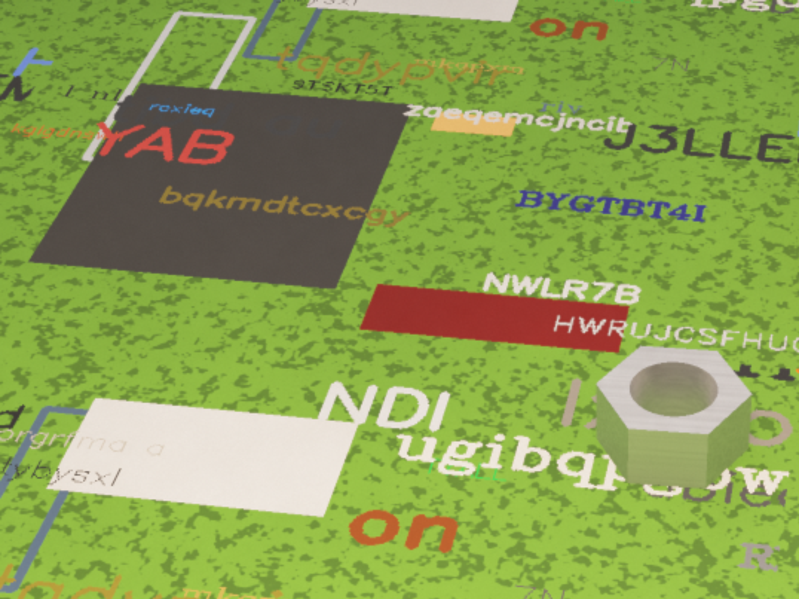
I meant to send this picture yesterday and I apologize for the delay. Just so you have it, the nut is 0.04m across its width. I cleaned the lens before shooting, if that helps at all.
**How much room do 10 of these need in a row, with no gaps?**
0.4m

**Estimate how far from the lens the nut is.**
0.54m

